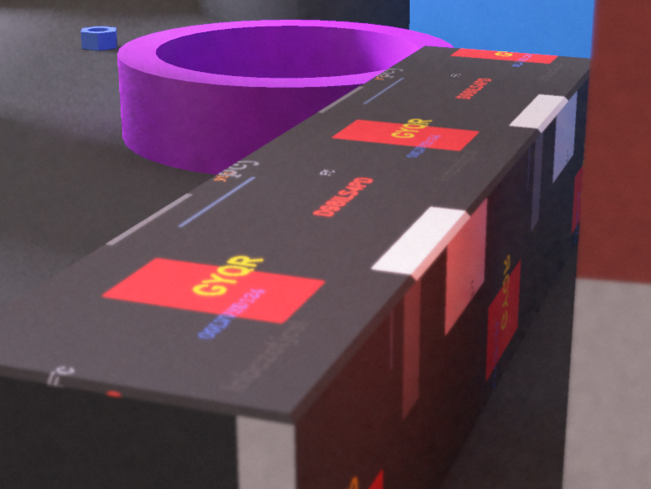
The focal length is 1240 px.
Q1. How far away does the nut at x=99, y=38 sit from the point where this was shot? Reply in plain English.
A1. The depth of the nut at x=99, y=38 is 47.5 cm.

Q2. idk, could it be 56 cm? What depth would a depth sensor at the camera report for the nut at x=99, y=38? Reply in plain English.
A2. The depth of the nut at x=99, y=38 is 47.5 cm.

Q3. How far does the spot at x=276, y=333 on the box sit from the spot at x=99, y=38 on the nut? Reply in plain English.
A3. The Euclidean distance from the spot at x=99, y=38 on the nut to the spot at x=276, y=333 on the box measures 35.8 cm.

